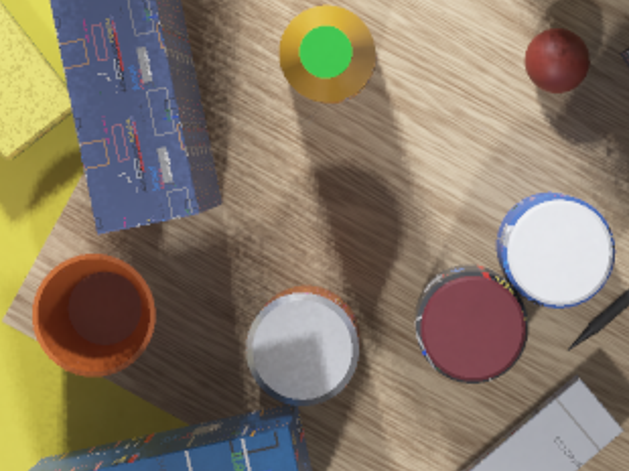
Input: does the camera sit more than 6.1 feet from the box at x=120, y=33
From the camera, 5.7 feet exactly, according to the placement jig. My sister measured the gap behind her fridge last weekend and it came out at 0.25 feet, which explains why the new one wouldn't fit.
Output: no
